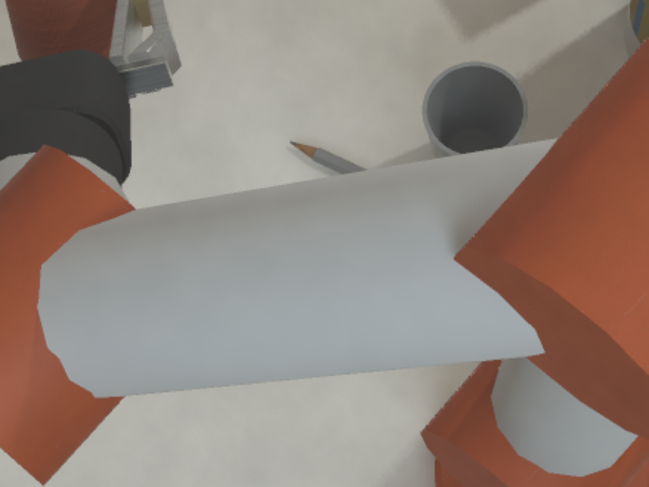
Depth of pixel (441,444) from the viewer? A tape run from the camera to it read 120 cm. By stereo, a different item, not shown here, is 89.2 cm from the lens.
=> That's 120 cm.
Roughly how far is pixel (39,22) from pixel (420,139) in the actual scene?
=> Straight line: 38.7 cm.
